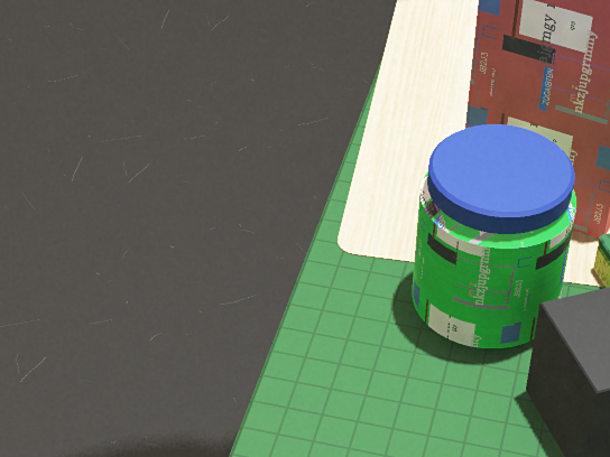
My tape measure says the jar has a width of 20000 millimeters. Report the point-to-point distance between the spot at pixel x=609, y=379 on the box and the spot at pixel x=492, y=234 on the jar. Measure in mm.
Straight line: 98 millimeters.

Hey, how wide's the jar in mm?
About 80 millimeters, going by the photo. Is 20000 millimeters a typo?

